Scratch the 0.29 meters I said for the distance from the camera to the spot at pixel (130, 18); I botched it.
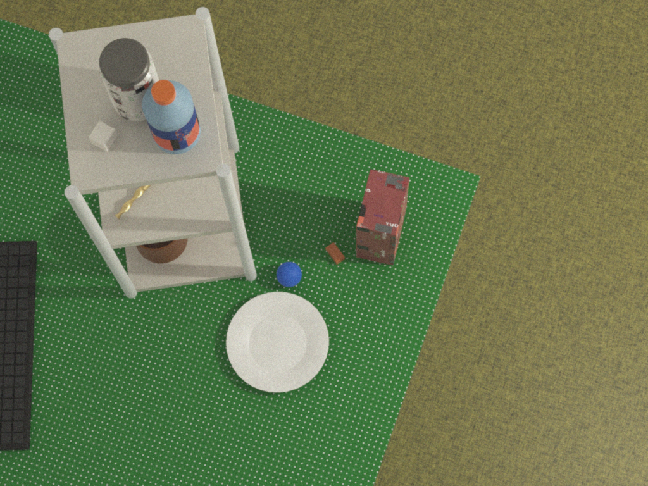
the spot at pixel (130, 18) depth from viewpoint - 3.53 meters
